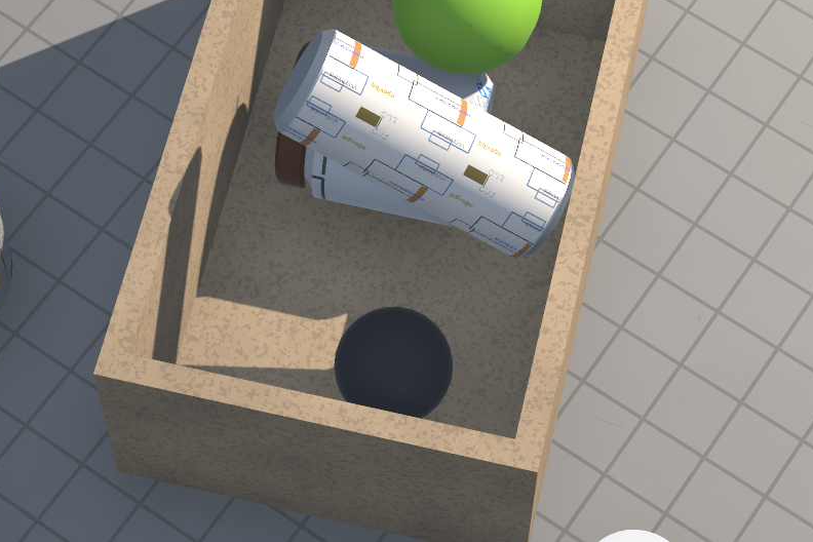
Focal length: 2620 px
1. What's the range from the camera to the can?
1178 mm
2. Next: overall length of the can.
138 mm
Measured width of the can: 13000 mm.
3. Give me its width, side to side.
About 52 mm, going by the photo. Is 13000 mm a typo?
